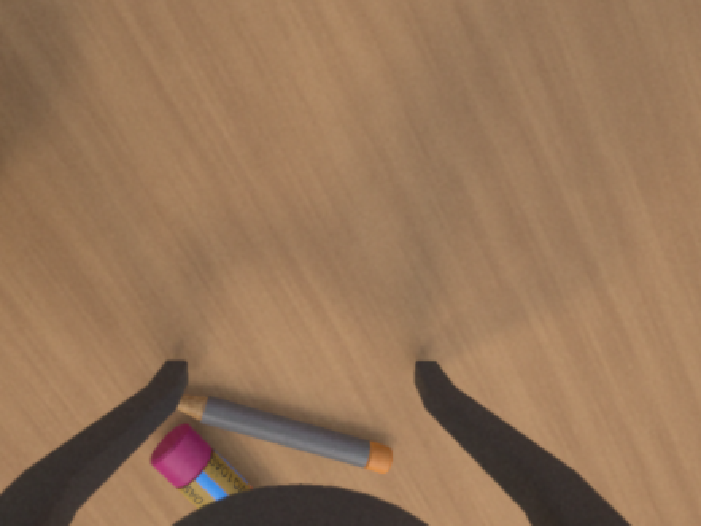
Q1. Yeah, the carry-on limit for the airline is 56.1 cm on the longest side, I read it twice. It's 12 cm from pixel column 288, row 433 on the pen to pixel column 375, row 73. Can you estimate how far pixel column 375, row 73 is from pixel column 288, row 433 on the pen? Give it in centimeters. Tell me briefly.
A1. Straight line: 12 cm.

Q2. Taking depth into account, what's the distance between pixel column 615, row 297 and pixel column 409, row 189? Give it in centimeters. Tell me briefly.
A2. 7.9 cm

